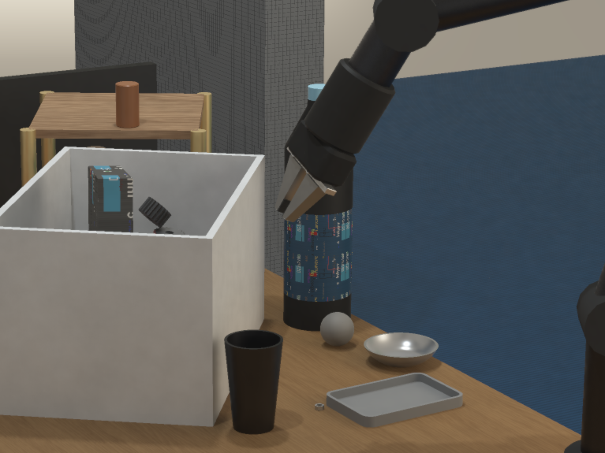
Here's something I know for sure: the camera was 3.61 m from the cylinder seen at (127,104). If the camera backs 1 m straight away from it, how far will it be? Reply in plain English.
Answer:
It works out to 4.61 m.
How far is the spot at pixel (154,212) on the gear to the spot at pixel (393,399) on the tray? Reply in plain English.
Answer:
The distance from the spot at pixel (154,212) on the gear to the spot at pixel (393,399) on the tray is 0.54 m.
